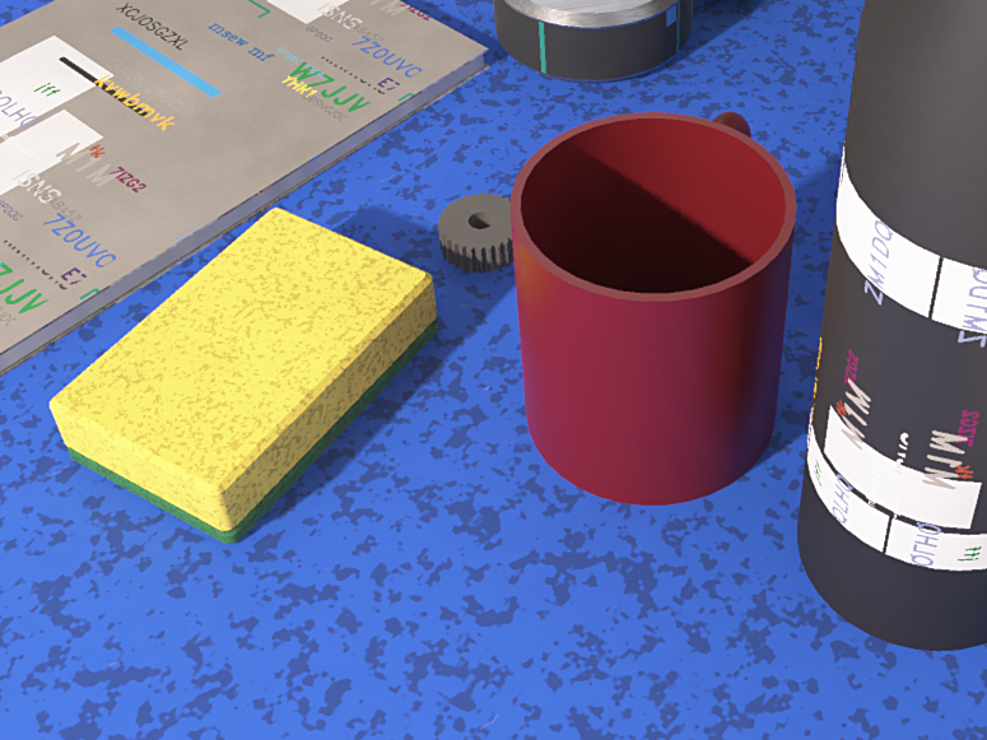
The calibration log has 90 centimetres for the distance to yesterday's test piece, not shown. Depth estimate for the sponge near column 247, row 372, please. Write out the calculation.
True size ≈ 11.0 cm
Endpoints: (127, 489), (360, 244)
Size in the image = √((360 − 127)² + (489 − 244)²) = 338 px
Focal length ≈ 1500 px
Distance = focal length × true size ÷ size in the image = 1500 × 11.0 ÷ 338 = 48.8 cm
